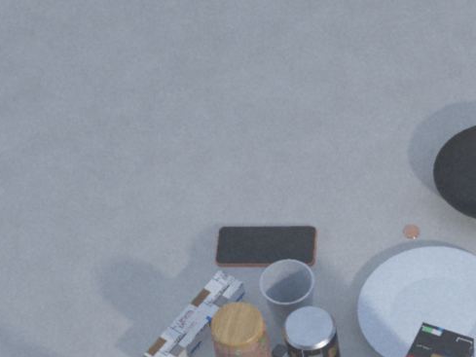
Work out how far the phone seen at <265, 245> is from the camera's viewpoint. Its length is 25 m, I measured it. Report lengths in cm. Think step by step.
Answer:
25 m can't be right, so I'll go by the picture.
Real span: about 15.1 cm
Endpoints: (216, 246), (315, 246)
Span in the image = 315 - 216 = 99 px
Focal length: about 1790 px
Depth = focal length * real span / span in the image = 1790 * 15.1 / 99 = 273.0 cm
